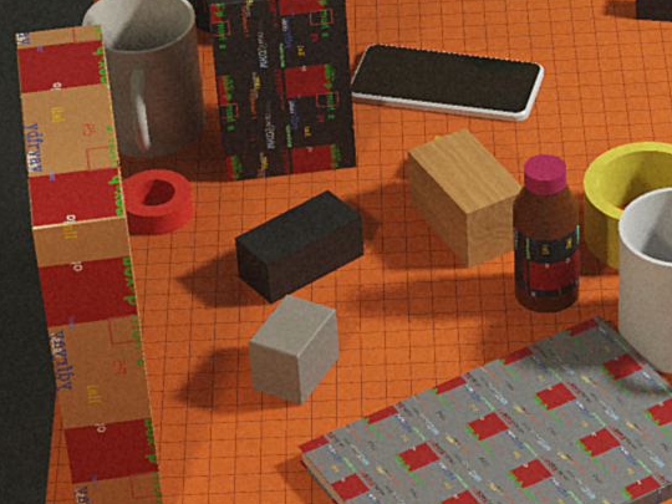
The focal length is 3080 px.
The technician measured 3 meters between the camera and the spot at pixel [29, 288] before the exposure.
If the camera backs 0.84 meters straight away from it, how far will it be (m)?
3.84
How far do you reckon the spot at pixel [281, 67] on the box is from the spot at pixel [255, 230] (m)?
0.11
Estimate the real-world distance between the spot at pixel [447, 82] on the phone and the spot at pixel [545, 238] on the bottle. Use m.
0.24
